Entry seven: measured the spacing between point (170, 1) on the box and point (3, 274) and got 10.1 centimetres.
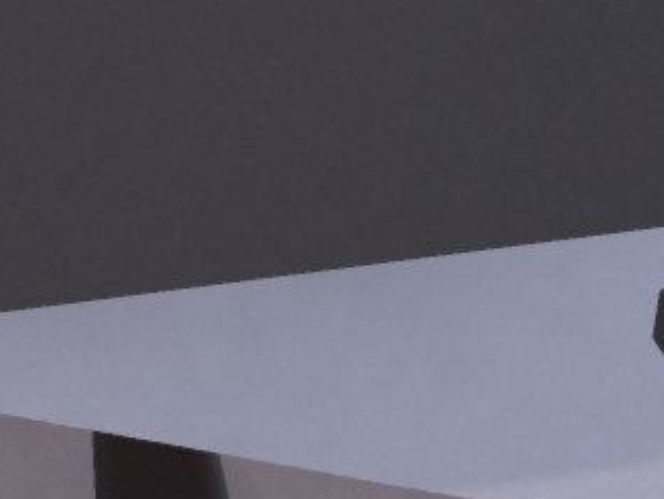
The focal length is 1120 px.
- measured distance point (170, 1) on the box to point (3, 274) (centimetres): 10.1
